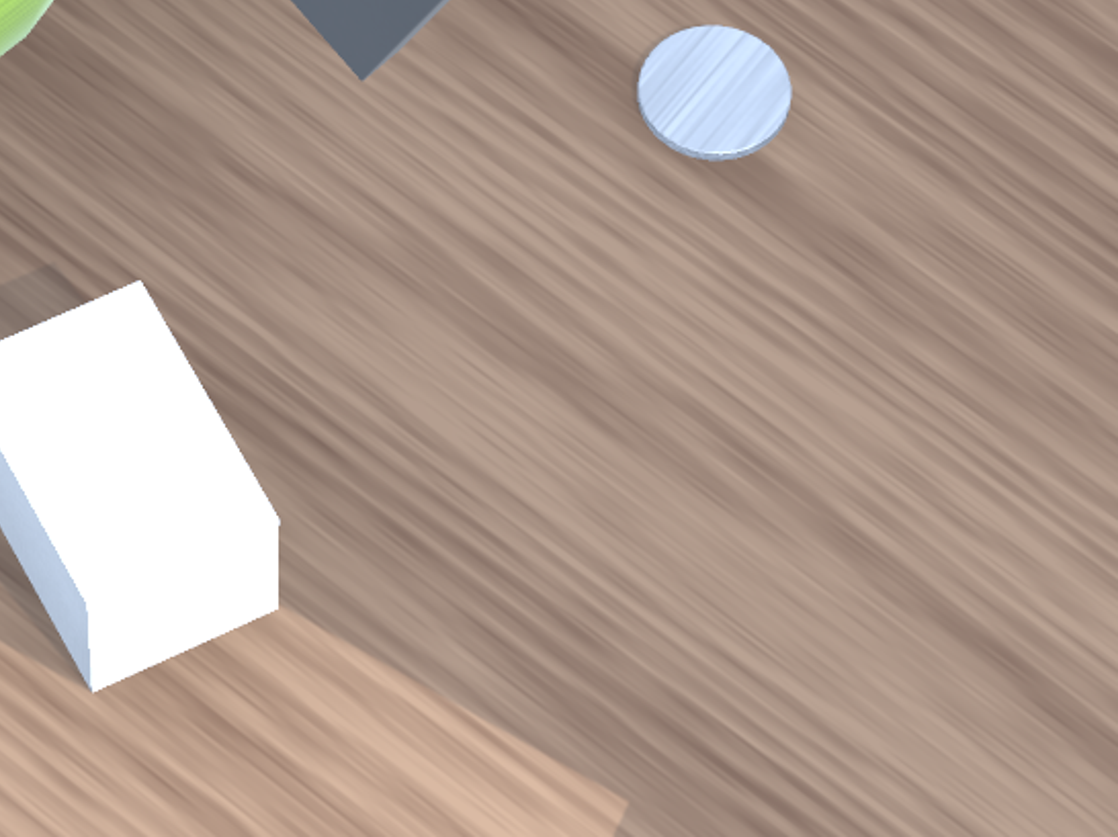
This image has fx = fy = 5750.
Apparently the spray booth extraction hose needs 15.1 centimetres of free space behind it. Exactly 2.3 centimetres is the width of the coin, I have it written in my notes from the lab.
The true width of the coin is 2.3 centimetres.
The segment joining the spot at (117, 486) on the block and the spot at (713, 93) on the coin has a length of 12.3 centimetres.
